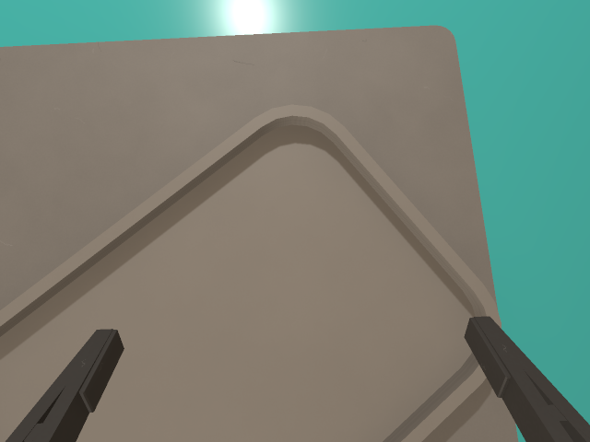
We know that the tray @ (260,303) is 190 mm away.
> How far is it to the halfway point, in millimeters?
95 mm
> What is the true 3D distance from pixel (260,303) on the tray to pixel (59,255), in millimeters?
110 mm
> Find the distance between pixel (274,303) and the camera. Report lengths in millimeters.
190 mm
